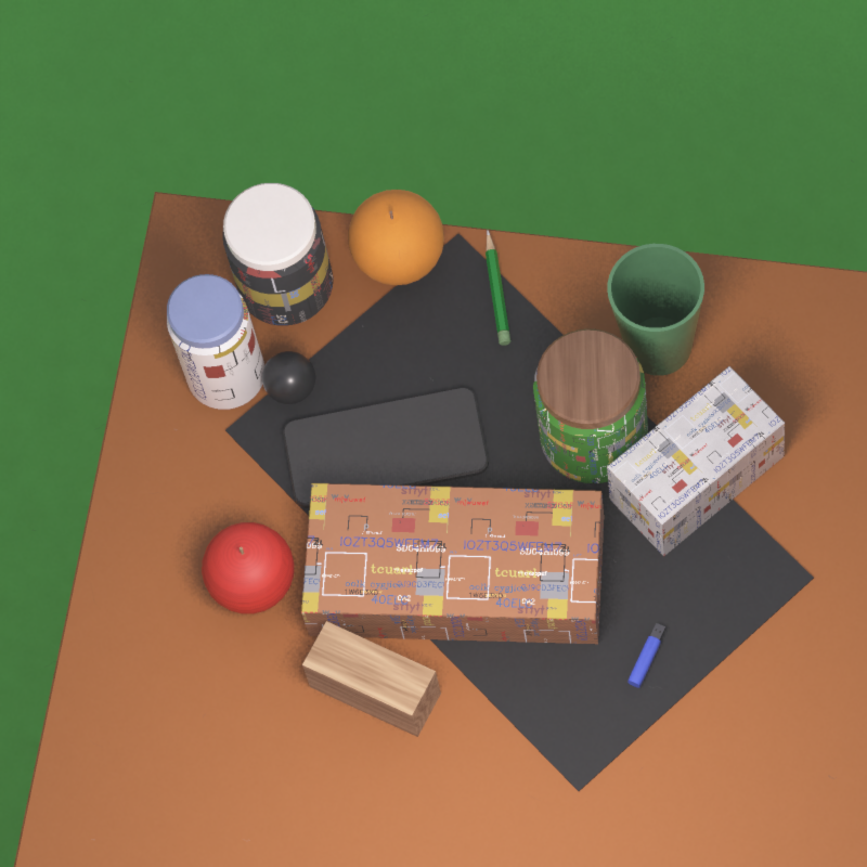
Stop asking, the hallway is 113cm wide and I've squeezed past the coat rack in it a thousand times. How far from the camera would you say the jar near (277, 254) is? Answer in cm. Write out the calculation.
Physical size ≈ 7.6 cm
Endpoints: (230, 268), (323, 240)
Size in pixels = √((323 - 230)² + (268 - 240)²) = 97 px
Focal length ≈ 3570 px
Depth = focal length · physical size / size in pixels = 3570 · 7.6 / 97 = 279.7 cm
